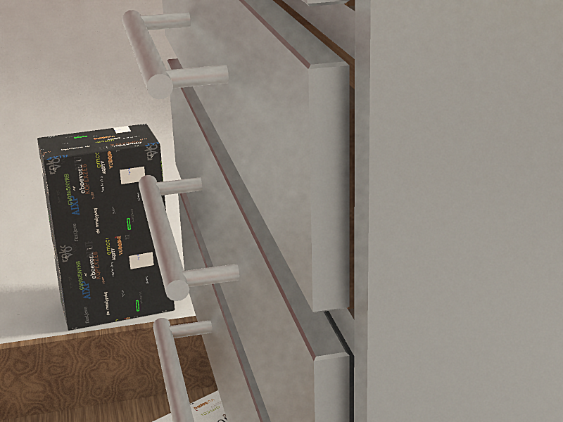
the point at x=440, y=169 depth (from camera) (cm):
26
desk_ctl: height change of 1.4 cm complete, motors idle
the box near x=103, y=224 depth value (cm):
84
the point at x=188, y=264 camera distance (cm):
67
